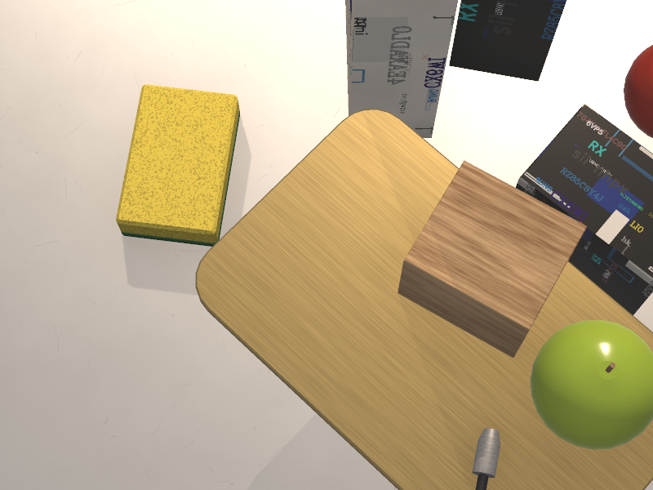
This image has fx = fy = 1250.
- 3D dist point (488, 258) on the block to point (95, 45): 33.4 centimetres.
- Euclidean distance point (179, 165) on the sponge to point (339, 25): 15.1 centimetres.
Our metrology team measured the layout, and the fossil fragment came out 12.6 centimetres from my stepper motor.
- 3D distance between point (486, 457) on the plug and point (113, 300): 25.8 centimetres.
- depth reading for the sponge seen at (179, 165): 77.3 centimetres.
